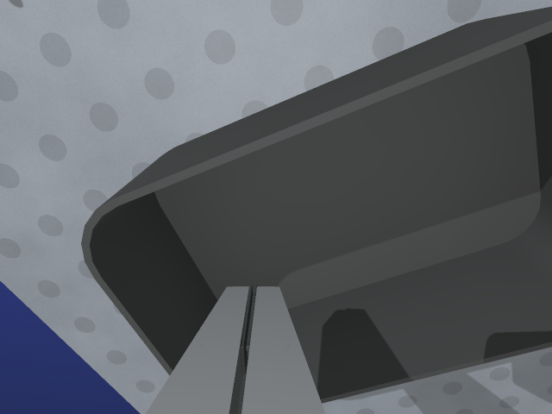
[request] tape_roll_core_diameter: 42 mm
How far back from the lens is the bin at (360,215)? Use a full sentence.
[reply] The bin at (360,215) sits 154 mm from the camera.
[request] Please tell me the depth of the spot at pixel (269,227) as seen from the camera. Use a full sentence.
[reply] The spot at pixel (269,227) has a depth from the camera of 157 mm.
